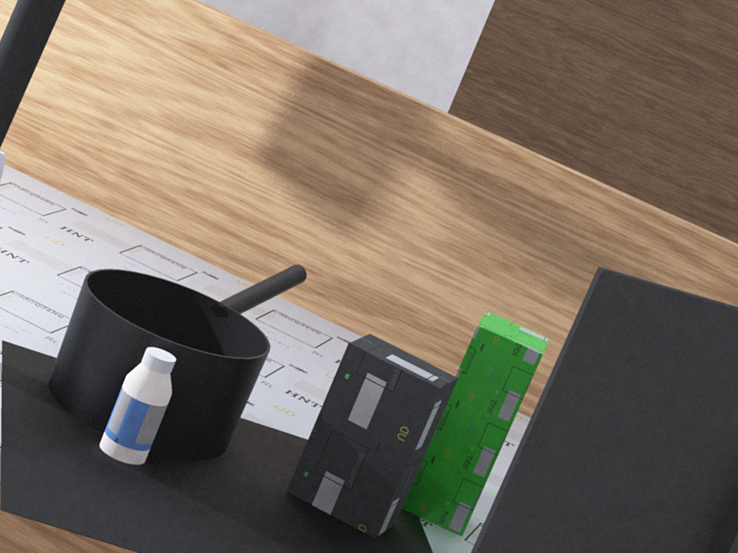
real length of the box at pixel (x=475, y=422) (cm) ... 22
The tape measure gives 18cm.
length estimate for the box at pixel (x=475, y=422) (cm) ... 18
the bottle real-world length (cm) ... 9
